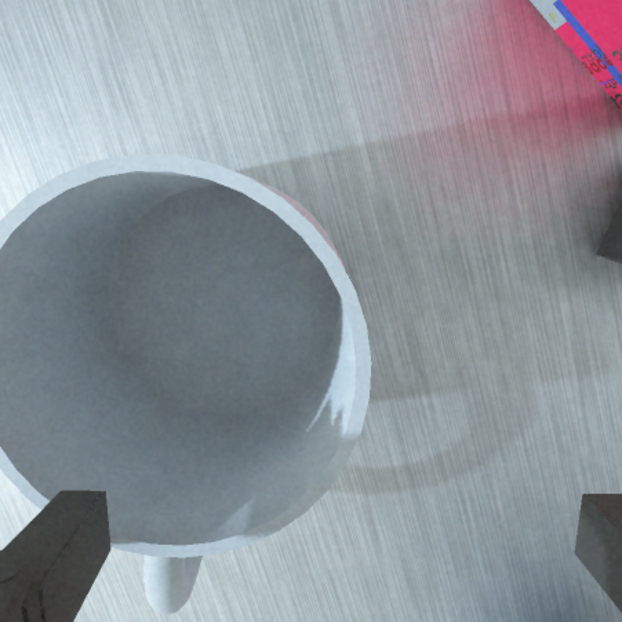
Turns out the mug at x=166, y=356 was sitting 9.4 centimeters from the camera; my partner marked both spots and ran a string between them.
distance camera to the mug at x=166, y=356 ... 9.4 centimeters
